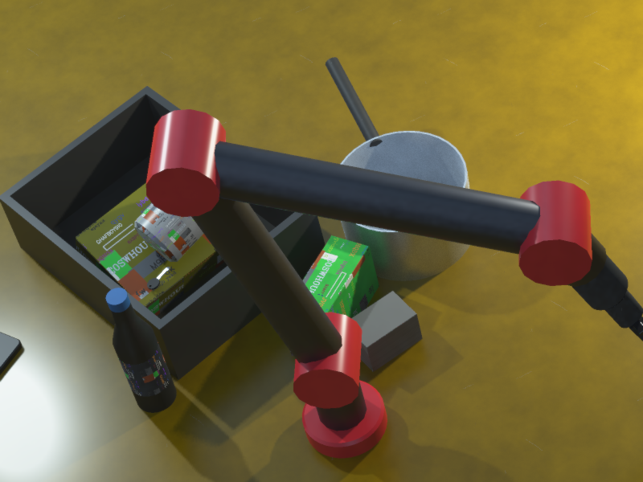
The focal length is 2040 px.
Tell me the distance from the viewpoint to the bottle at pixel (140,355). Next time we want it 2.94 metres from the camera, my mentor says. 2.85 metres
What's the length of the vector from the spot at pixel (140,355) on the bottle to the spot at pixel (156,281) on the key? 0.19 metres
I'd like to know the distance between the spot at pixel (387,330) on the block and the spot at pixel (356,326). 0.14 metres
